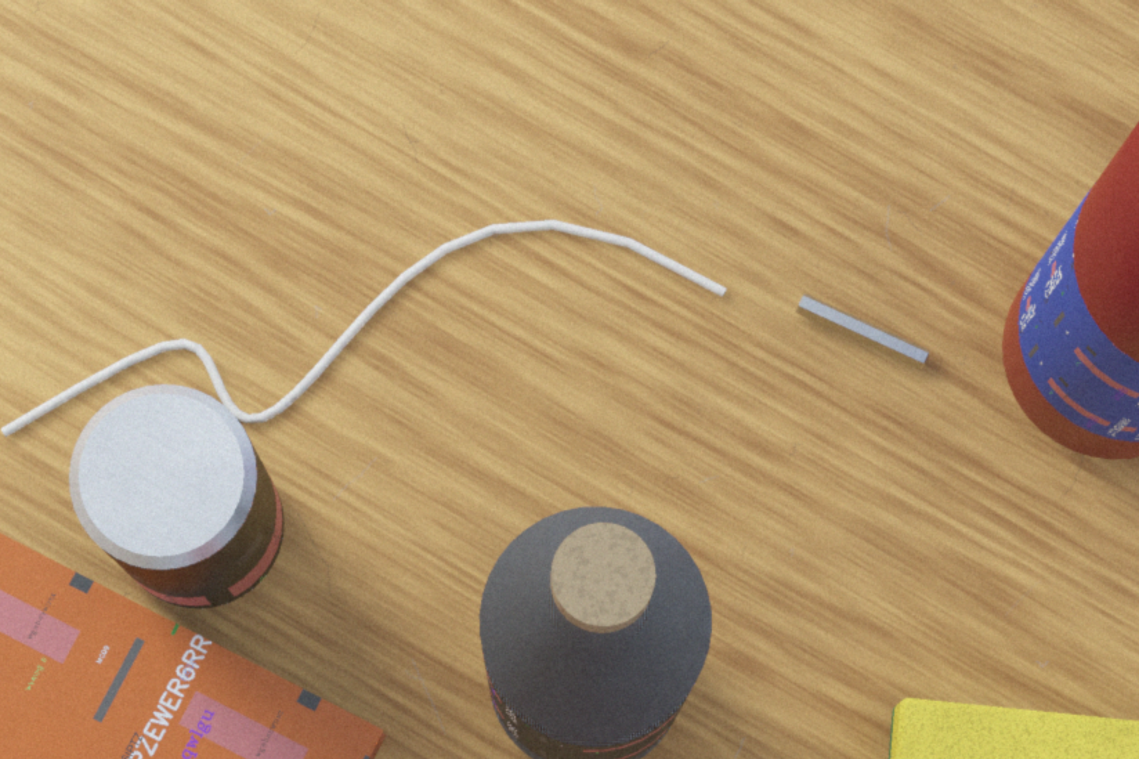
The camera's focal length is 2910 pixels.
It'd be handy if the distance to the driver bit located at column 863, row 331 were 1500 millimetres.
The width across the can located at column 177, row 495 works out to 63 millimetres.
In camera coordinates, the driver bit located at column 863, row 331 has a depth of 1146 millimetres.
